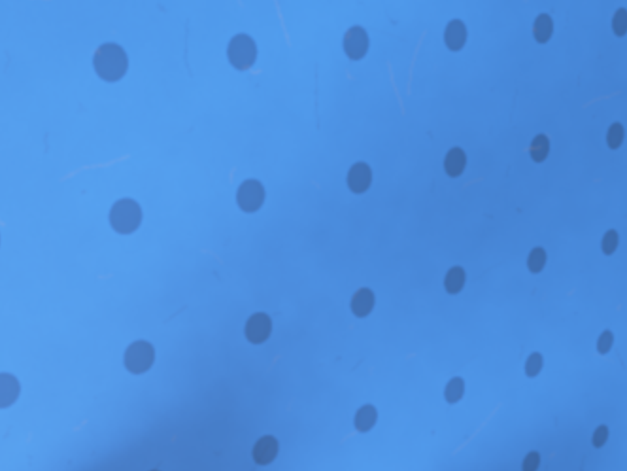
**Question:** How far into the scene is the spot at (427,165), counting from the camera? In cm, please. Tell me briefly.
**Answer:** The spot at (427,165) sits 21 cm from the camera.

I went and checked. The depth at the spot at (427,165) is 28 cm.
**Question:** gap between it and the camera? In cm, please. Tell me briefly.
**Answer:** The depth of the spot at (427,165) is 28 cm.

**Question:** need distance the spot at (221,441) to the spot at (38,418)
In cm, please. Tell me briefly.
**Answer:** The Euclidean distance from the spot at (221,441) to the spot at (38,418) measures 6 cm.

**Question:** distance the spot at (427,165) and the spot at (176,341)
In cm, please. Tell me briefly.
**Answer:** The spot at (427,165) and the spot at (176,341) are 10 cm apart.

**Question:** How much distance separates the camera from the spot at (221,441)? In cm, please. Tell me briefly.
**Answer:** The spot at (221,441) sits 24 cm from the camera.

